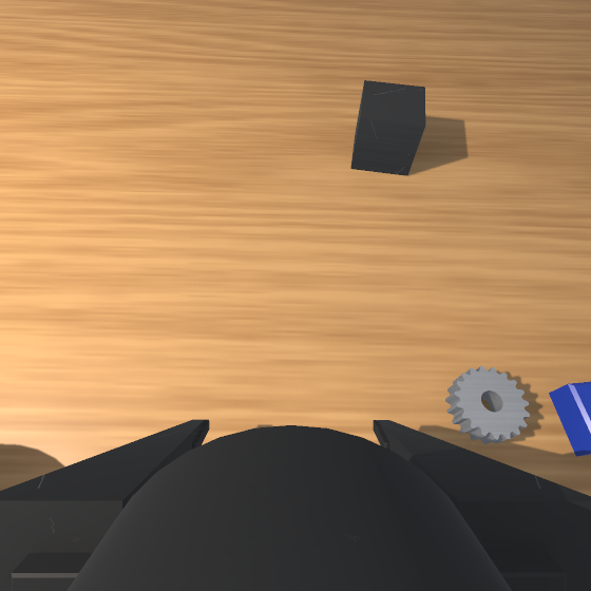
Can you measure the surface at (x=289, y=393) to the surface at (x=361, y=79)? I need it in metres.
0.268
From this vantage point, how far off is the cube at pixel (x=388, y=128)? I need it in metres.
0.234
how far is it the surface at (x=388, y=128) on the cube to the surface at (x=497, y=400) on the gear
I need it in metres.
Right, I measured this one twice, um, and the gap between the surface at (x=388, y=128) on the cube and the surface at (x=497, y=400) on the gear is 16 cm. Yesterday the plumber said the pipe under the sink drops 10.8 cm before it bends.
0.16
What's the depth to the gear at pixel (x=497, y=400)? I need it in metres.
0.172
